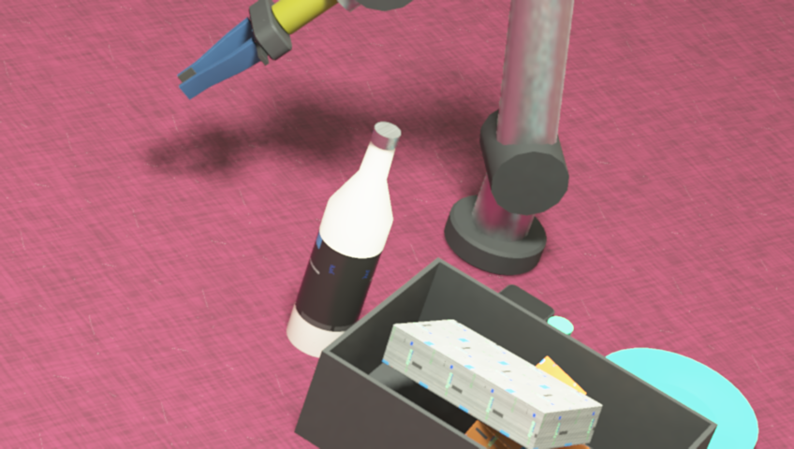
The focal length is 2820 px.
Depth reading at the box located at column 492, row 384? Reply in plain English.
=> The range from the camera to the box located at column 492, row 384 is 3.05 meters.
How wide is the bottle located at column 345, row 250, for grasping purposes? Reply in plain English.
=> Edge to edge, the bottle located at column 345, row 250 spans 0.07 meters.
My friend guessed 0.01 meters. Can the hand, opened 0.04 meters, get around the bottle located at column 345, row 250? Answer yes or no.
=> No.
